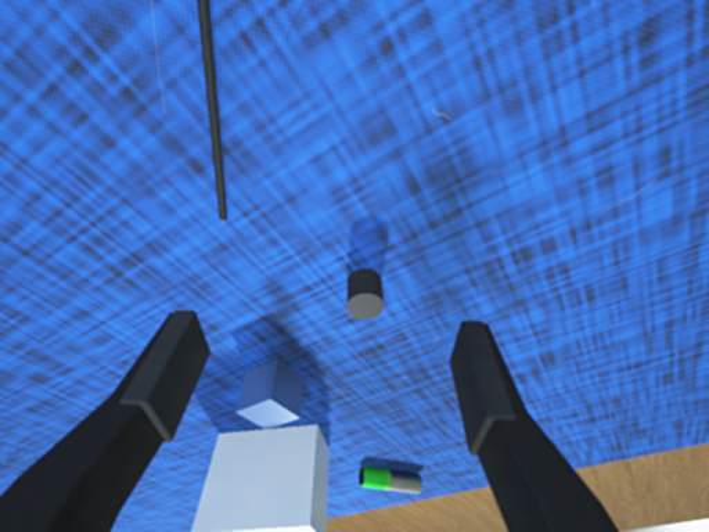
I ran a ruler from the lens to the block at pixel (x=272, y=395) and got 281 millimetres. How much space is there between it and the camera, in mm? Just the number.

281

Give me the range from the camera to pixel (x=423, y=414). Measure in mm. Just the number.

376

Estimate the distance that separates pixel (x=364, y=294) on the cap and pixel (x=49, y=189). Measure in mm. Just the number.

194

